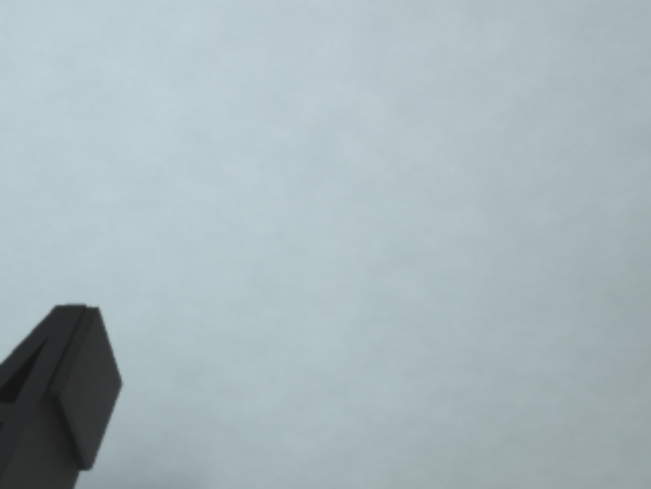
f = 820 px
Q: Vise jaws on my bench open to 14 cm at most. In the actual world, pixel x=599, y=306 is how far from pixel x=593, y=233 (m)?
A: about 0.2m
